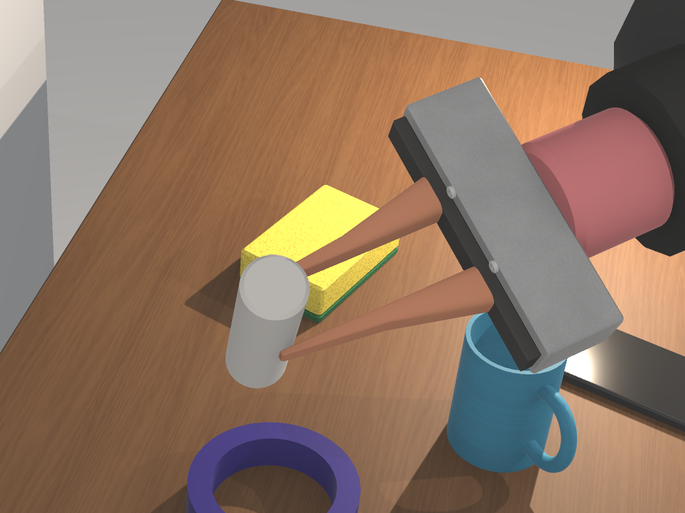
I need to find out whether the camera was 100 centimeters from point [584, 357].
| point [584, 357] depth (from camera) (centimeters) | 99 |
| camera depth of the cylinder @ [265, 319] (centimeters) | 48 |
